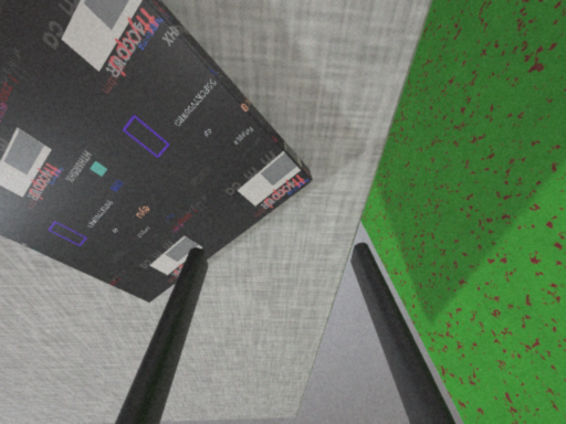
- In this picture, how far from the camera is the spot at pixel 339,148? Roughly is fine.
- 11 cm, roughly.
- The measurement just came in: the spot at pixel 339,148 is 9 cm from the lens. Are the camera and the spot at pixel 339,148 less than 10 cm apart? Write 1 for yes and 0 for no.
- 1
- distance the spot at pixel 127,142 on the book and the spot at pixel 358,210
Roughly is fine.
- Straight line: 9 cm.
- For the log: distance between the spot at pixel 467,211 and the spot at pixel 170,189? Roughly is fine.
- I get 37 cm.
